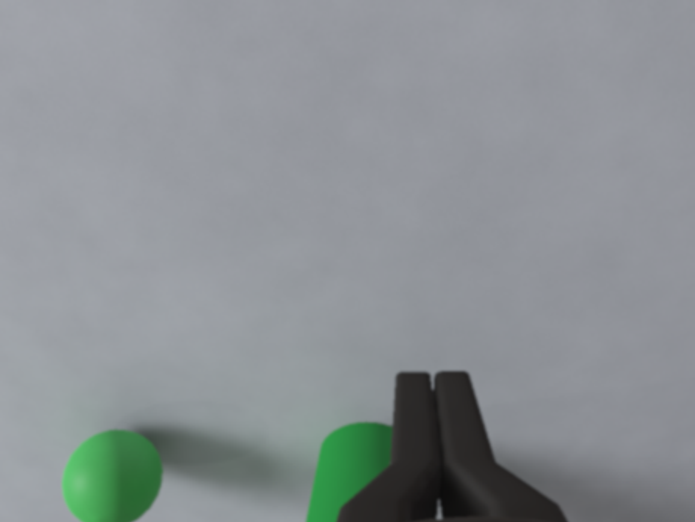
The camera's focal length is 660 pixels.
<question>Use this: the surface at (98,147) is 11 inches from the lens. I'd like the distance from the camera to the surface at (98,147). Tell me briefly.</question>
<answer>The depth is 11 inches.</answer>
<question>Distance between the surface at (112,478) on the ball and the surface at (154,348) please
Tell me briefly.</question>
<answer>I get 3 inches.</answer>
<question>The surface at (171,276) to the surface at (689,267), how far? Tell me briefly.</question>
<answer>I get 10 inches.</answer>
